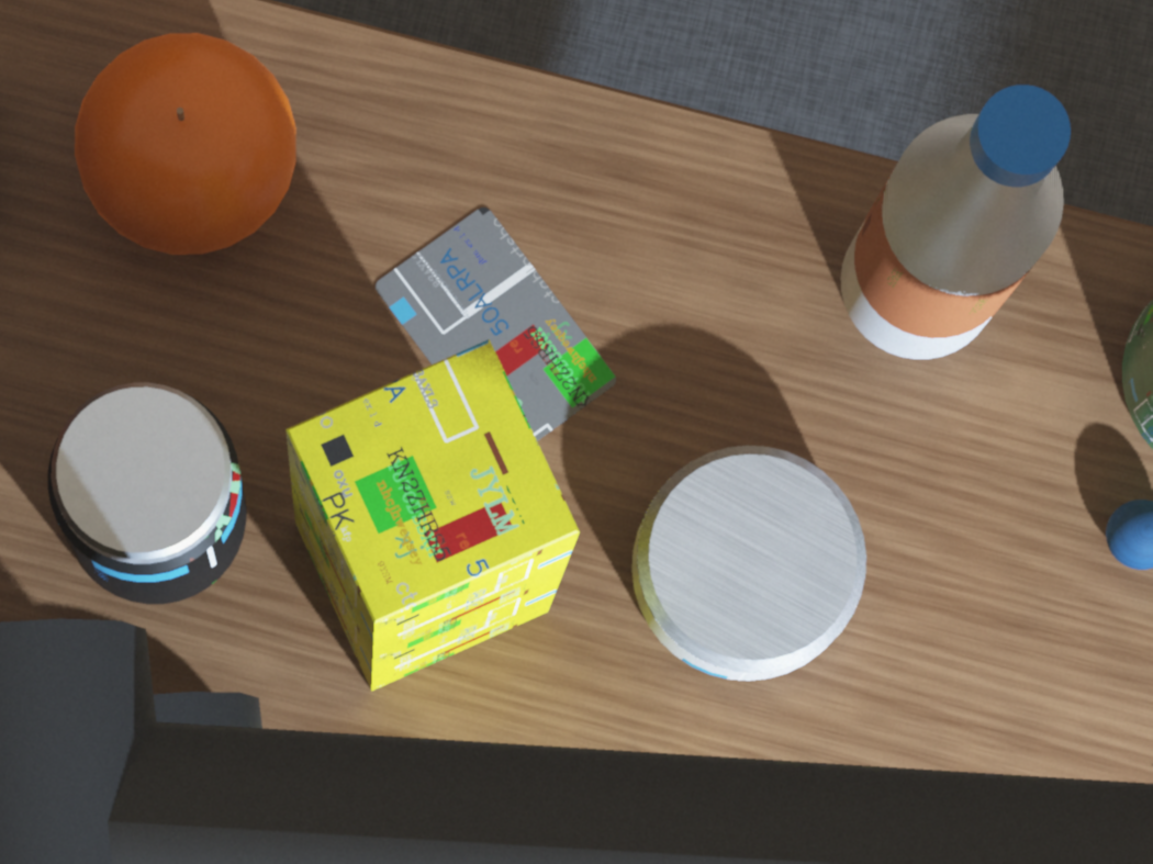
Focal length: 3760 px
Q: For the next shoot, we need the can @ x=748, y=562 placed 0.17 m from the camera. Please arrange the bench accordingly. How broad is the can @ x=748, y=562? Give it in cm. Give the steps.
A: Distance from the camera ≈ 138.7 cm
Endpoints: (653, 499), (843, 626)
Size in the image = √((843 - 653)² + (626 - 499)²) = 229 px
Real size = distance from the camera × size in the image / focal length = 138.7 × 229 / 3760 = 8.4 cm
